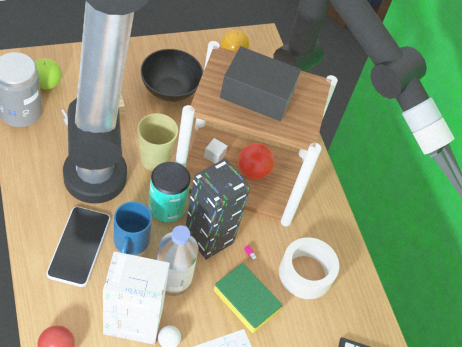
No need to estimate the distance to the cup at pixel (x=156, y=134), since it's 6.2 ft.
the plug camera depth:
5.9 ft.
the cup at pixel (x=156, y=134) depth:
6.2 ft.
